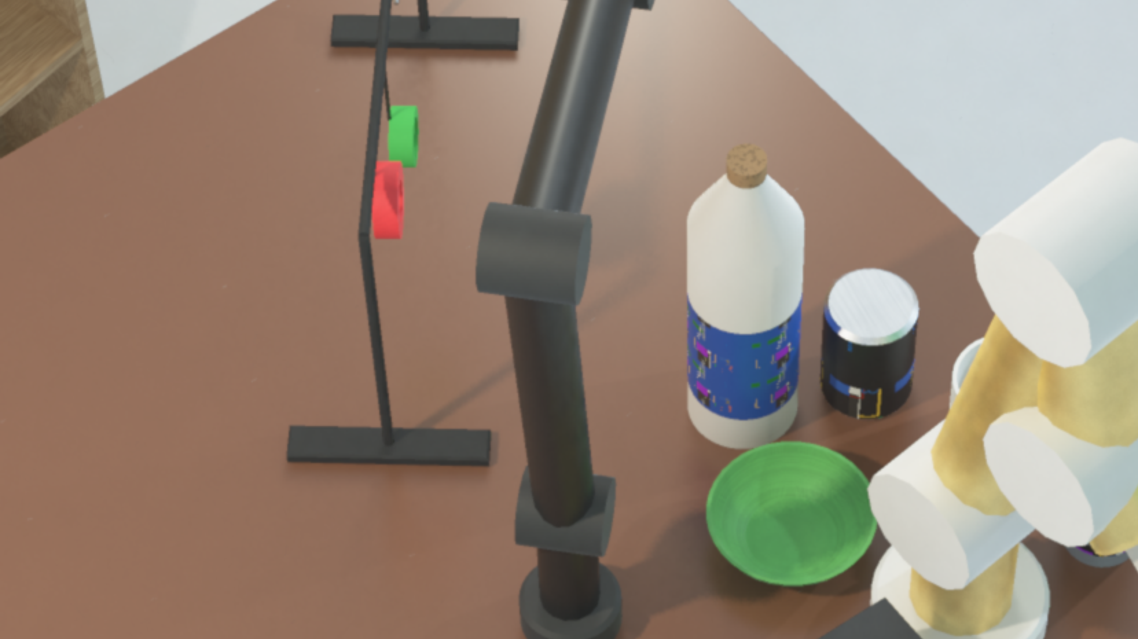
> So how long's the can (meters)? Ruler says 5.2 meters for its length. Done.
Roughly 0.12 meters. The 5.2 meters figure must have the wrong number or unit.
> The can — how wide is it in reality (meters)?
That'd be about 0.07 meters.
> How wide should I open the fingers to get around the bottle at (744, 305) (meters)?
About 0.09 meters across.
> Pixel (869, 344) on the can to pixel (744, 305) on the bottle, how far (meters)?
Somewhere around 0.13 meters.
